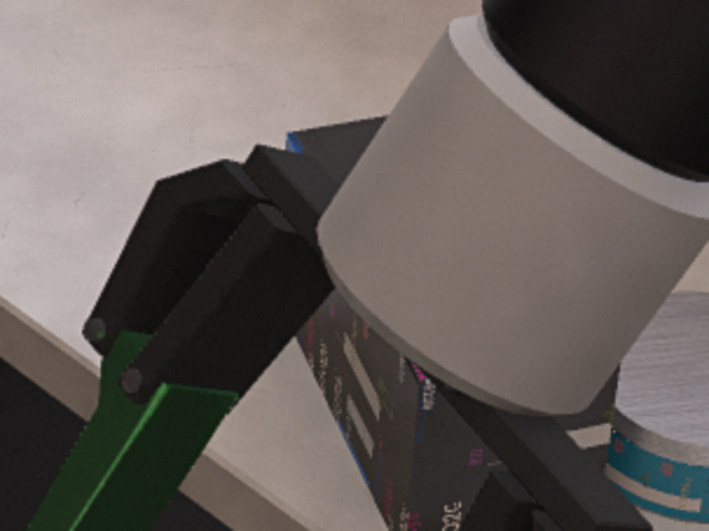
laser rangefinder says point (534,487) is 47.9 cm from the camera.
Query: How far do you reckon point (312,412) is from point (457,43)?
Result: About 54.2 cm.
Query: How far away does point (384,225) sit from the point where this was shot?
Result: About 48.1 cm.
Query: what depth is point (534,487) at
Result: 47.9 cm.
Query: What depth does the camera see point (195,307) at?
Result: About 53.4 cm.
